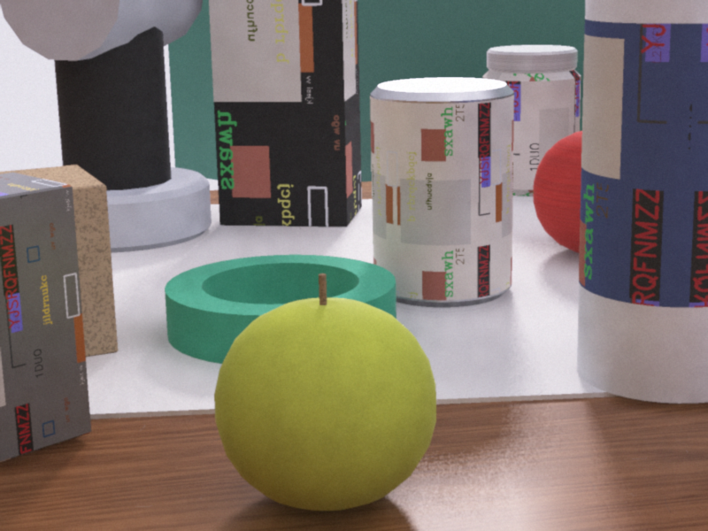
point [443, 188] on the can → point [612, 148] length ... 14.2 cm
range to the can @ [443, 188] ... 62.3 cm
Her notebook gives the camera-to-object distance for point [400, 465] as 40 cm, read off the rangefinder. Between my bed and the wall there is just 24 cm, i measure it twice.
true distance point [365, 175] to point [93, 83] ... 473.8 cm
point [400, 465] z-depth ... 40 cm
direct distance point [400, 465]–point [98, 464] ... 12.6 cm
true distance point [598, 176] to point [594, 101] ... 3 cm
